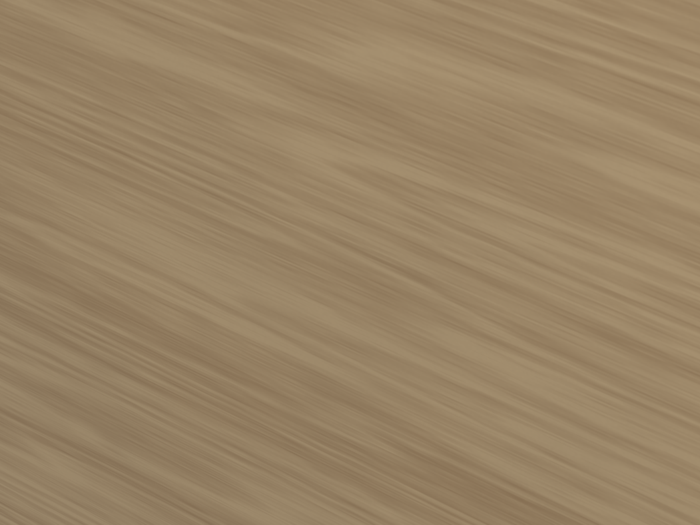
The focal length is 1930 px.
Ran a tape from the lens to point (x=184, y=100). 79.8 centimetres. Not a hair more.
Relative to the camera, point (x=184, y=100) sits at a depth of 79.8 centimetres.
